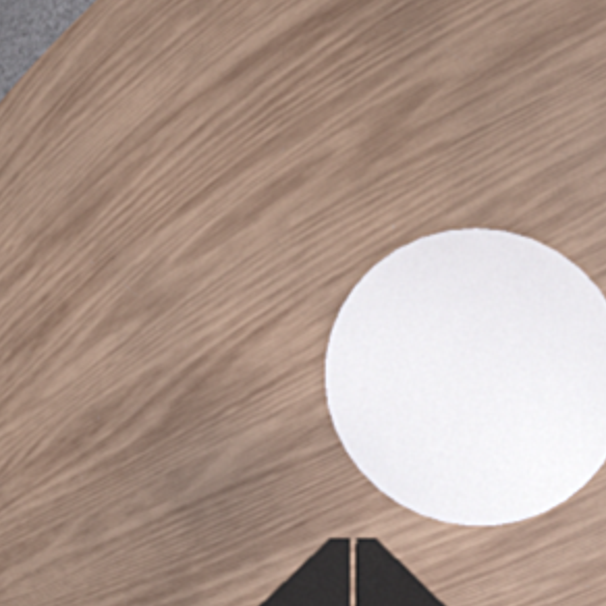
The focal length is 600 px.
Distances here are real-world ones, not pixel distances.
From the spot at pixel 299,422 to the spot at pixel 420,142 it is 4.3 inches.
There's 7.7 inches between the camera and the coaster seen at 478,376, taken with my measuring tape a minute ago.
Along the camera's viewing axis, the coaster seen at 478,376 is 7.7 inches out.
